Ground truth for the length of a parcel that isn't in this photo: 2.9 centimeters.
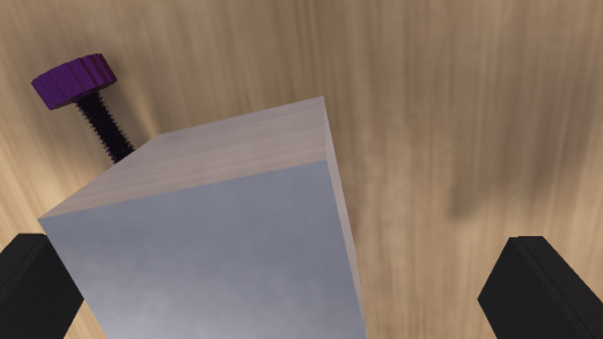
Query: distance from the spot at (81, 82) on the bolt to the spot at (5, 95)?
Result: about 4.1 centimeters
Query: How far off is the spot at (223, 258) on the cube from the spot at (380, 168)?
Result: about 6.4 centimeters
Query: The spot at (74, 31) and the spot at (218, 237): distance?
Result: about 8.1 centimeters
